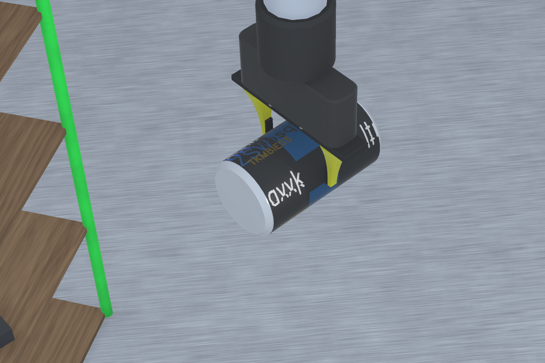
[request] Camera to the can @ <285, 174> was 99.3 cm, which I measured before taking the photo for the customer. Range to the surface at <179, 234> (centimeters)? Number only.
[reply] 215.8
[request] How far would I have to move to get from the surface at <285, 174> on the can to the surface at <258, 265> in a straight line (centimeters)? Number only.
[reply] 112
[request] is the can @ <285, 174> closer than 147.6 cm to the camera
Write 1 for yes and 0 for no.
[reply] 1
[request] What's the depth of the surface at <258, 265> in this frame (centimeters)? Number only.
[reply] 210.4
